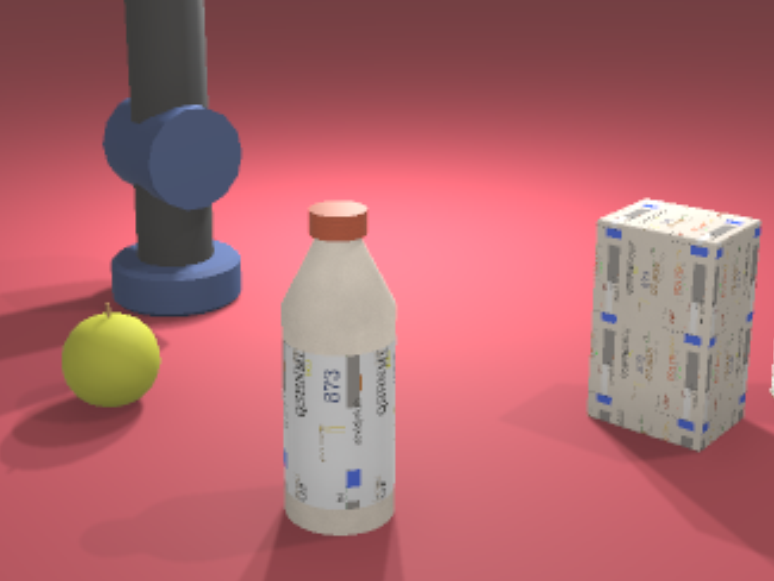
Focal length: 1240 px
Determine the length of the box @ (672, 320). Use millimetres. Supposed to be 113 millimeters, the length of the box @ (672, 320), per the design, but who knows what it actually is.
142 millimeters

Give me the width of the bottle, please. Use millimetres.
57 millimeters

